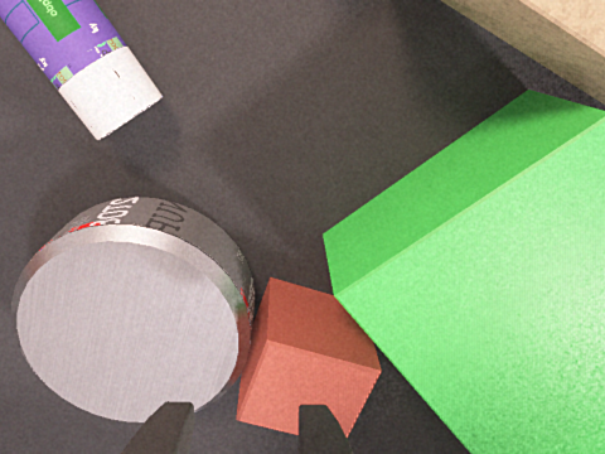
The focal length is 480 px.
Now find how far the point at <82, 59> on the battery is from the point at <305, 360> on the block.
about 0.117 meters
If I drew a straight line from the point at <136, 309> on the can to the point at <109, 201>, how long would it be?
about 0.044 meters
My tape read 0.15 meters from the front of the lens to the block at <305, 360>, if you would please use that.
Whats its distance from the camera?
0.15 meters
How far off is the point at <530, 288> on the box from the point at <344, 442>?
about 0.072 meters
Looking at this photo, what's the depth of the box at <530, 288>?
about 0.139 meters
